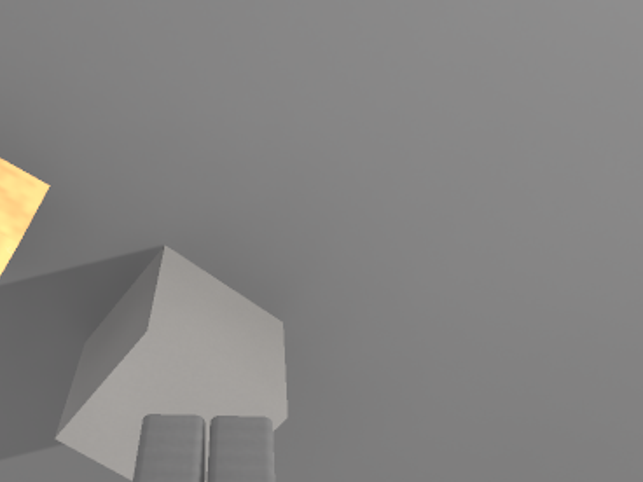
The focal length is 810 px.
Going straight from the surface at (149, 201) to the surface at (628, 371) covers 0.111 metres.
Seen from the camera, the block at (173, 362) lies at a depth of 0.138 metres.
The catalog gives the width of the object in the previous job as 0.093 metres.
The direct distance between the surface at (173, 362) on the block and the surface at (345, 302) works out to 0.046 metres.
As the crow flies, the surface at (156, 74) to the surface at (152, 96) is 0.004 metres.
